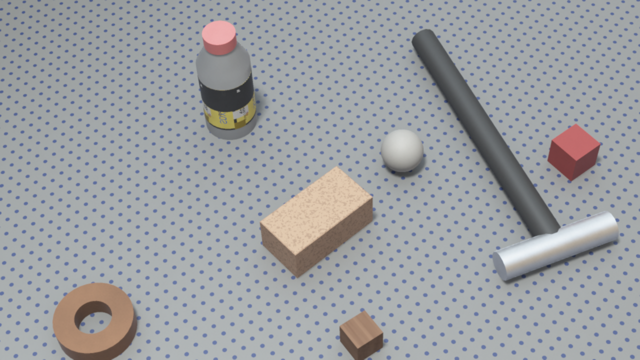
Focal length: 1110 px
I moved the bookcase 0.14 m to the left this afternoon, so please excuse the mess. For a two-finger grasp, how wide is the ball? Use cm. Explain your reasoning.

Distance from the camera ≈ 102.6 cm
Edge pixels: (381, 150), (423, 150)
Span in pixels = 423 - 381 = 42 px
Actual span = distance from the camera × span in pixels / focal length = 102.6 × 42 / 1110 = 3.9 cm
